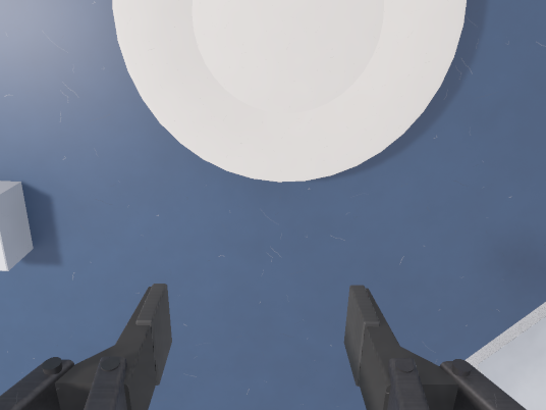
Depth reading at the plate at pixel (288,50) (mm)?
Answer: 282 mm
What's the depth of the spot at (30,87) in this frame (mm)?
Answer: 292 mm
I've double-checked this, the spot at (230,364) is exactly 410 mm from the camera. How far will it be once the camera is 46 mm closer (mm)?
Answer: 364 mm
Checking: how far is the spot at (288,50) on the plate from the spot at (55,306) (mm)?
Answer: 315 mm
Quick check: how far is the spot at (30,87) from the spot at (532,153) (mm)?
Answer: 399 mm
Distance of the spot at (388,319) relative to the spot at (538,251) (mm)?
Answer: 146 mm
